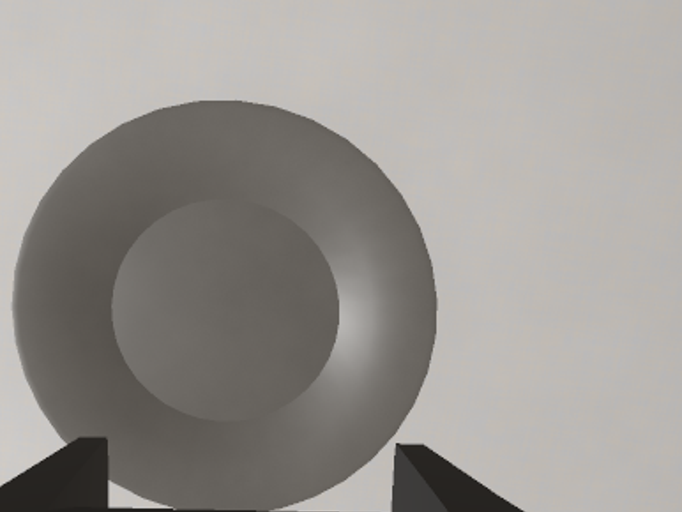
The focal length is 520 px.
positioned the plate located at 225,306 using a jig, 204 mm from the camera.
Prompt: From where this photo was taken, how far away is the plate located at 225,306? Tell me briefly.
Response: 204 mm, going by the figure you gave.

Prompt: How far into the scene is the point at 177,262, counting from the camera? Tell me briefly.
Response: 199 mm from the camera.

